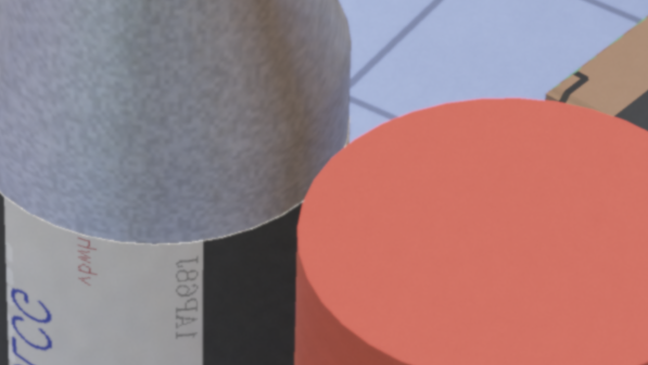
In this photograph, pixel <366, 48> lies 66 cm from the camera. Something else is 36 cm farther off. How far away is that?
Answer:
102 cm
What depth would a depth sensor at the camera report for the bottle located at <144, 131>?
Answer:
52.2 cm
